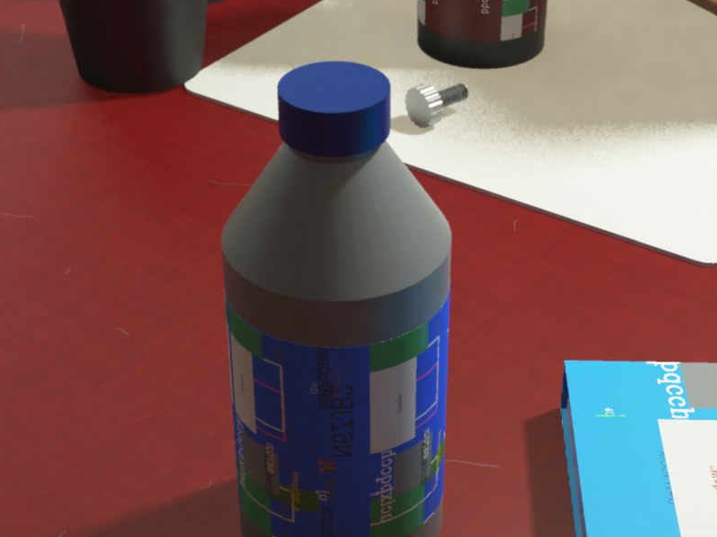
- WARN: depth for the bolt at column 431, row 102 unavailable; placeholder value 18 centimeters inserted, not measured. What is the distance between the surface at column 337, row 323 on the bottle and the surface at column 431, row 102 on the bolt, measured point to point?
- Approximately 29.9 centimeters.
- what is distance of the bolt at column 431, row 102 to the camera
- Approximately 68.4 centimeters.
